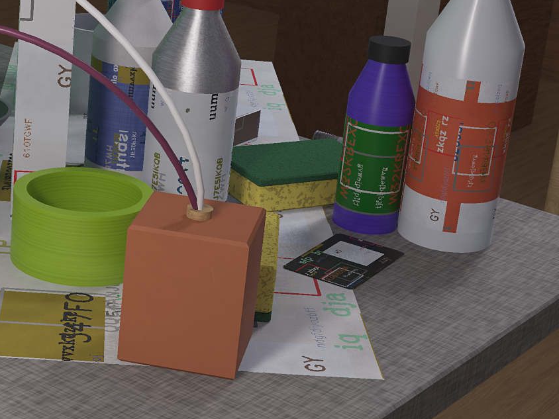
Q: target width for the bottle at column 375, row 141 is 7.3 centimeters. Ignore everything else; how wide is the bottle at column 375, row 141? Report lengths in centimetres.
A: 4.7 centimetres
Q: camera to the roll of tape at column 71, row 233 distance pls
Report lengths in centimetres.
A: 91.6 centimetres
